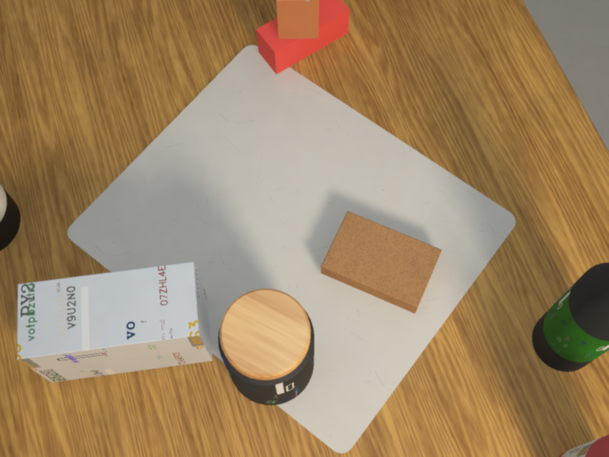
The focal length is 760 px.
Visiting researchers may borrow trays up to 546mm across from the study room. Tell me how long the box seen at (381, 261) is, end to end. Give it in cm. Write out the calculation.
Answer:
Depth ≈ 74.8 cm
Edges: (333, 241), (427, 281)
Size in pixels = sqrt((427 - 333)^2 + (281 - 241)^2) = 102 px
Physical size = depth * size in pixels / focal length = 74.8 * 102 / 760 = 10.0 cm
